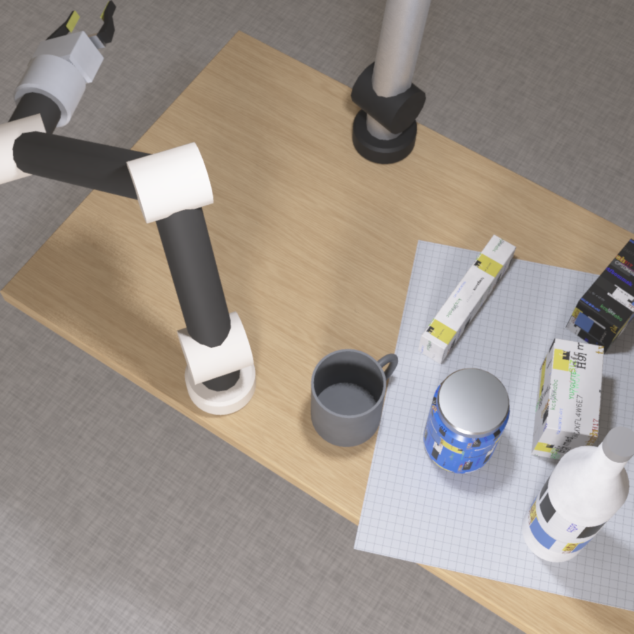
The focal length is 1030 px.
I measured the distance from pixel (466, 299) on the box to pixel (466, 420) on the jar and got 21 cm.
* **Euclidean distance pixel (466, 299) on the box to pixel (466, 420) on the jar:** 21 cm
